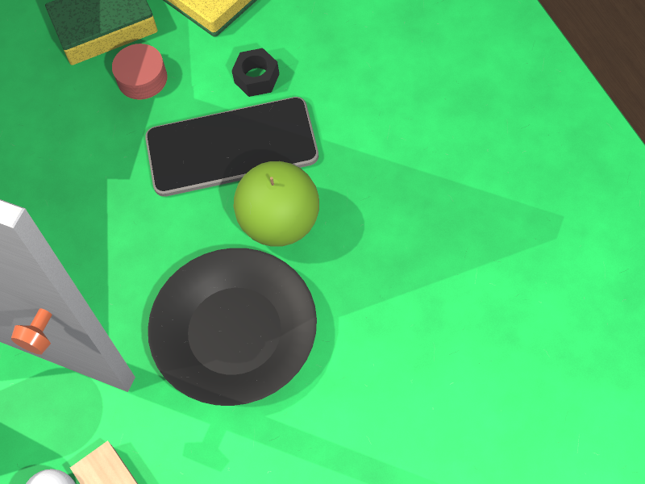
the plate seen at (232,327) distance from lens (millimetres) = 893
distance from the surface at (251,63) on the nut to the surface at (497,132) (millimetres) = 244
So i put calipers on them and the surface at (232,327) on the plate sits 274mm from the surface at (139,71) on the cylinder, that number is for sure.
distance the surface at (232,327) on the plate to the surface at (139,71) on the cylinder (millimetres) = 274
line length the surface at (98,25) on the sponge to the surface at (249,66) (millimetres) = 151
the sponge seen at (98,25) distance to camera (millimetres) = 1014
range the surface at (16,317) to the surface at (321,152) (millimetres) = 322
